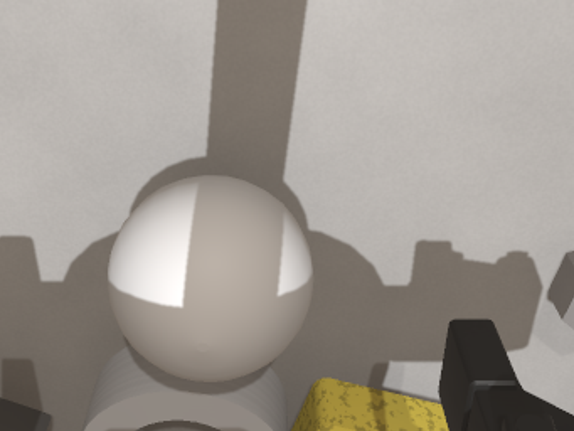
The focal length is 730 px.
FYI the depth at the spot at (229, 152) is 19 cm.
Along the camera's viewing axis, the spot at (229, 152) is 19 cm out.
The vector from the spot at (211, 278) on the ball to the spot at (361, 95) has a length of 6 cm.
